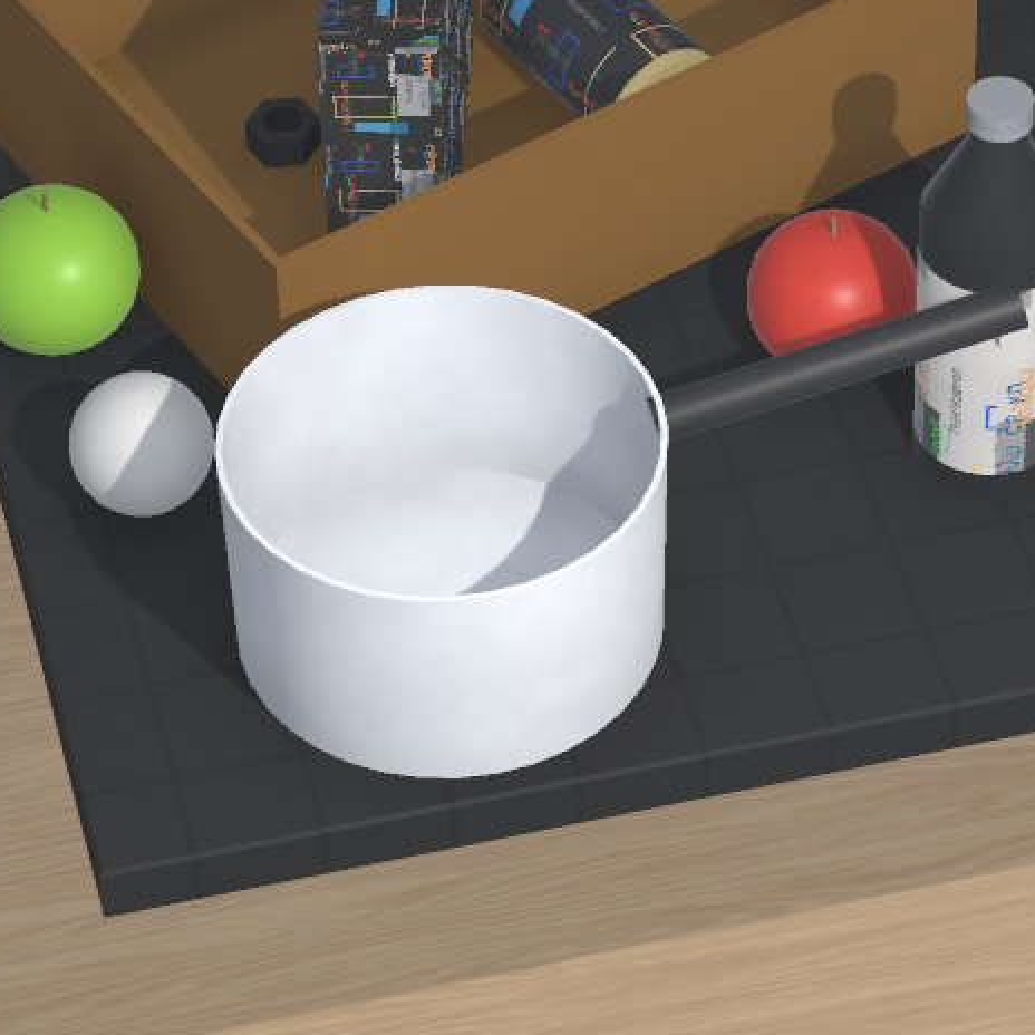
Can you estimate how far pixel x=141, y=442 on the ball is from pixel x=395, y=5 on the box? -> 0.24 m
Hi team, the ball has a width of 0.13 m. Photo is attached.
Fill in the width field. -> 0.13 m
